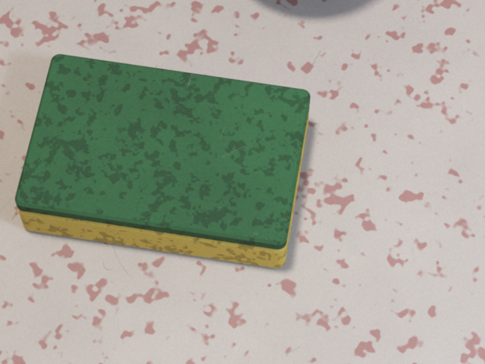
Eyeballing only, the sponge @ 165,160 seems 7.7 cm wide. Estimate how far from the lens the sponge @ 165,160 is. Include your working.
Actual size ~ 6.7 cm
Edge pixels: (148, 248), (175, 71)
Size in pixels = sqrt((175 - 148)**2 + (248 - 71)**2) = 179 px
Focal length ~ 1450 px
Distance = focal length * actual size / size in pixels = 1450 * 6.7 / 179 = 54.3 cm
